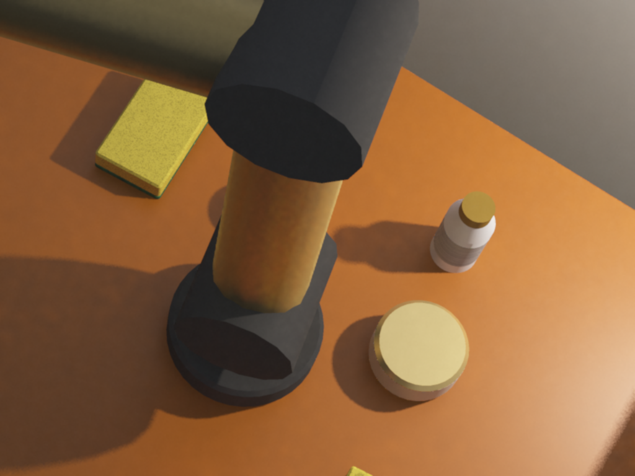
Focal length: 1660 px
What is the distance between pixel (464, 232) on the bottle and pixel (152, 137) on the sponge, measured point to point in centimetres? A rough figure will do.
29 centimeters.
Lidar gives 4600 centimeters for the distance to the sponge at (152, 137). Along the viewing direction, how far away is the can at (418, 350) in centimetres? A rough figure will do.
145 centimeters.
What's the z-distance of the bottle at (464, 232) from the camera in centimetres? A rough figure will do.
146 centimeters.
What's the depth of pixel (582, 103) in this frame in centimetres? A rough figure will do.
189 centimeters.
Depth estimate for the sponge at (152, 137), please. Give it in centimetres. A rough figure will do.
About 150 centimeters, going by the photo. Is 4600 centimeters a typo?
